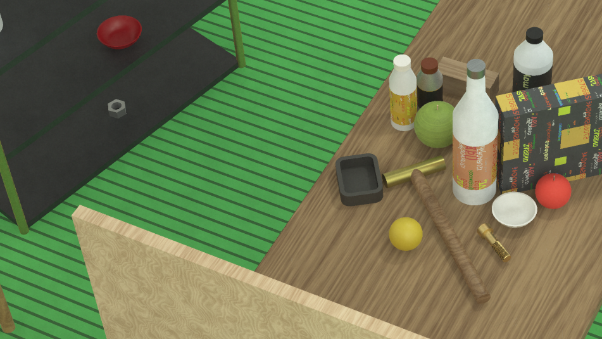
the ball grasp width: 0.05 m
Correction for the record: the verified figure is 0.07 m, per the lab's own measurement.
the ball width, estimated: 0.07 m
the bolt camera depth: 3.51 m
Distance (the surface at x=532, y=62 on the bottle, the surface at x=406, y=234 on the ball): 0.51 m
